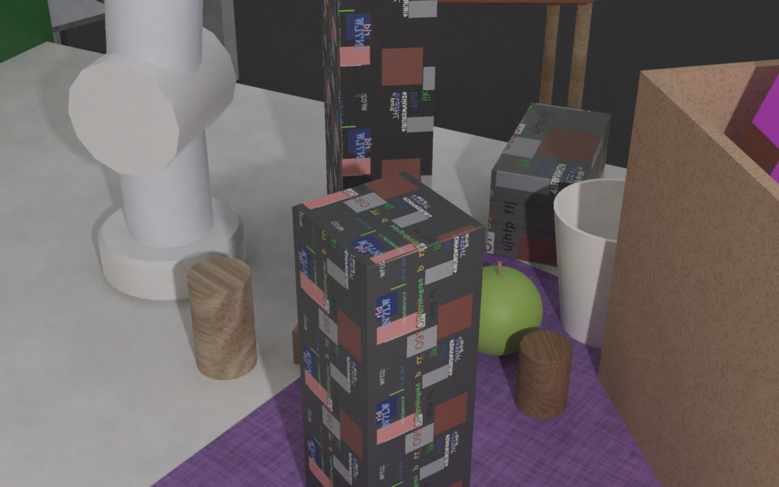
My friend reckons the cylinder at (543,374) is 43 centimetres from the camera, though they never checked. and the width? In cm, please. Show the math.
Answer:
Depth ~ 66.4 cm
Opposite edges: (517, 372), (569, 377)
Apparent size = sqrt((569 - 517)**2 + (377 - 372)**2) = 52 px
Focal length ~ 1060 px
Actual size = depth * apparent size / focal length = 66.4 * 52 / 1060 = 3.3 cm
